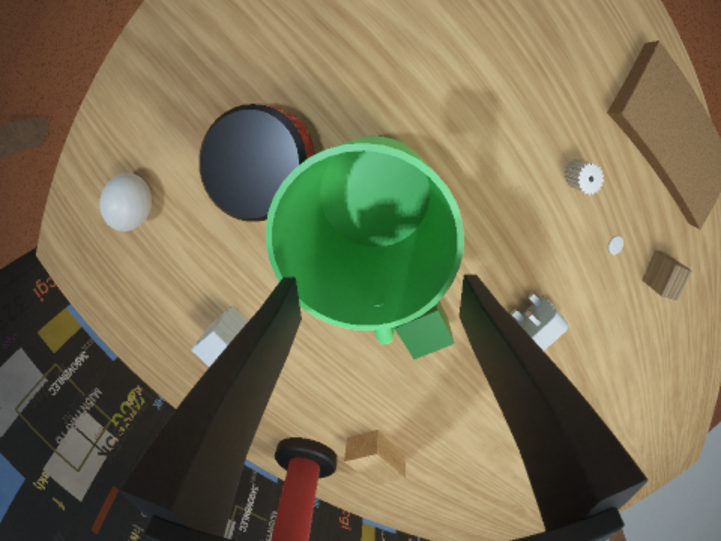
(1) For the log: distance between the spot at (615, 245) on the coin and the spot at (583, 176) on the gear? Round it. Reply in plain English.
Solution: From the spot at (615, 245) on the coin to the spot at (583, 176) on the gear it is 10 cm.
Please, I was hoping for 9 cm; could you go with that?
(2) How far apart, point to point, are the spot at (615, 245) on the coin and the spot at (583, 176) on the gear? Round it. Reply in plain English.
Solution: A string stretched from the spot at (615, 245) on the coin to the spot at (583, 176) on the gear would measure 10 cm.
